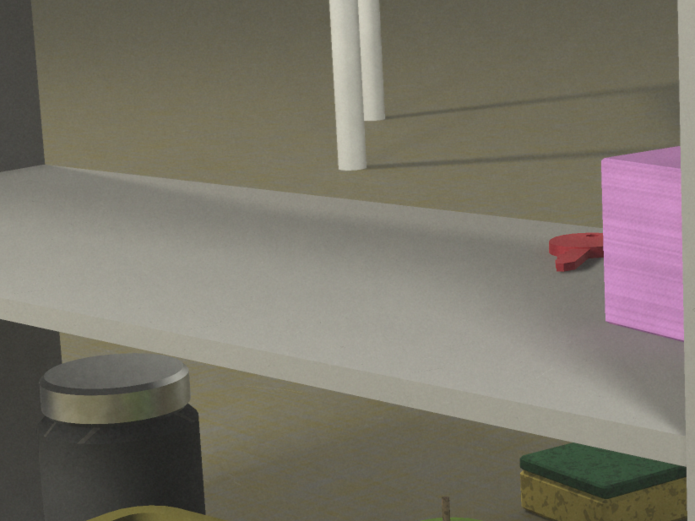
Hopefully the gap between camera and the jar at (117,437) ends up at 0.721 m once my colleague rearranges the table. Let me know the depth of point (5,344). around 0.853 m
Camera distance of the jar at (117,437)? around 0.719 m
